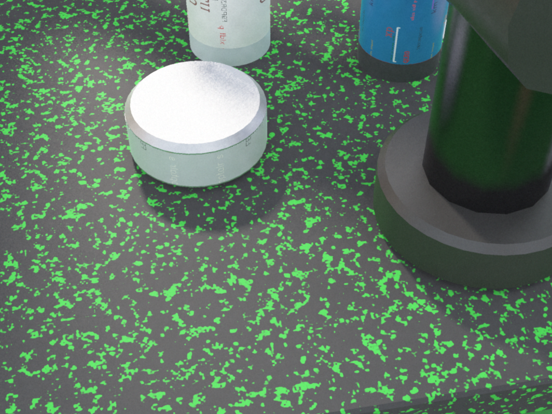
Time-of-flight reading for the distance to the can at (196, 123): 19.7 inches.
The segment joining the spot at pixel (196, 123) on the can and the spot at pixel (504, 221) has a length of 7.1 inches.
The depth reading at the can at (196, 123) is 19.7 inches.
